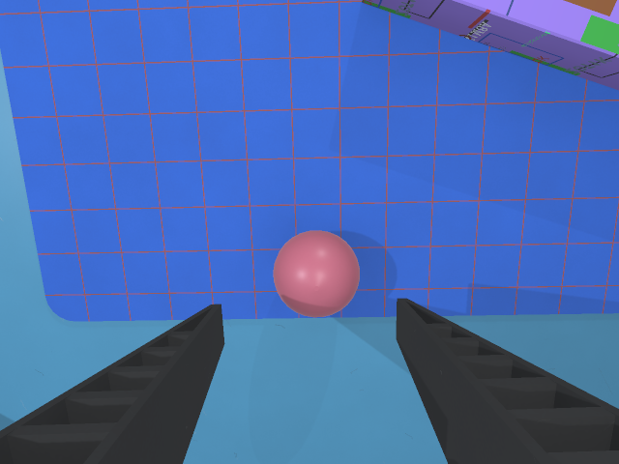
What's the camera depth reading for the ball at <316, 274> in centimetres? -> Approx. 15.4 cm.
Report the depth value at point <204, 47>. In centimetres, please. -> Approx. 17.6 cm.
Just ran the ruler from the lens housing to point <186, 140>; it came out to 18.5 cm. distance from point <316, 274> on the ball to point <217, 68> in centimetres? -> Approx. 11.5 cm.
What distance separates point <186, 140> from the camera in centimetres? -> 18.5 cm.
